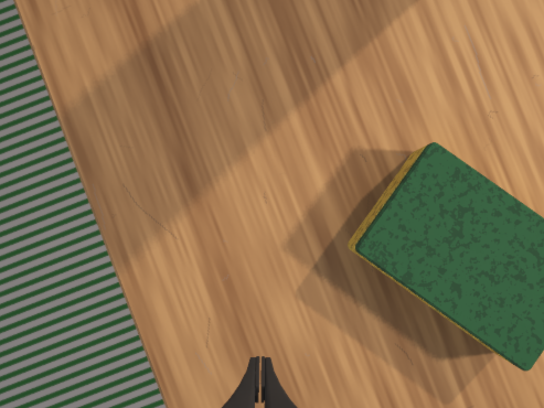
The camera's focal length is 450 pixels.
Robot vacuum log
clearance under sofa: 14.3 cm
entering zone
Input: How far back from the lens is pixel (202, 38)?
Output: The depth is 24.6 cm.
